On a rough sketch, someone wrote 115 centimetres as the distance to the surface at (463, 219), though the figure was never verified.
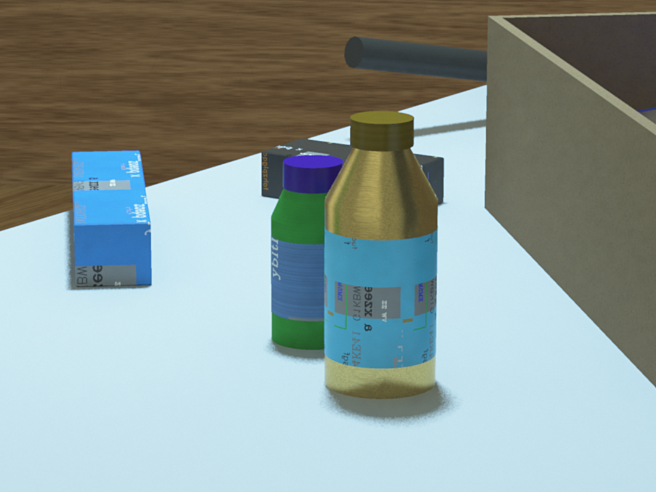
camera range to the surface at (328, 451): 106 centimetres.
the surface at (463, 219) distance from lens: 146 centimetres.
